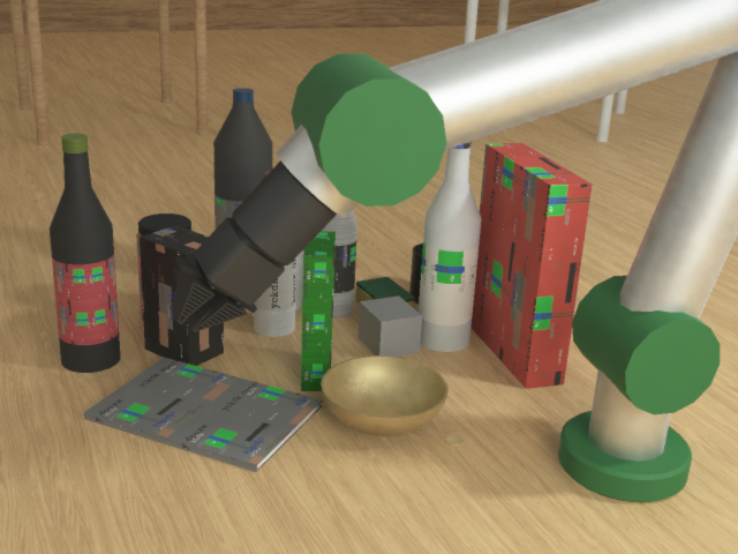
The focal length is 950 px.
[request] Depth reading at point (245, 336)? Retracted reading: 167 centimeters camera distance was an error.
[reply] Approximately 134 centimeters.
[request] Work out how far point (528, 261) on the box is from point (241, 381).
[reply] Approximately 39.4 centimeters.
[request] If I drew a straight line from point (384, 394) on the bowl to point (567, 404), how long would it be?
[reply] Approximately 23.4 centimeters.
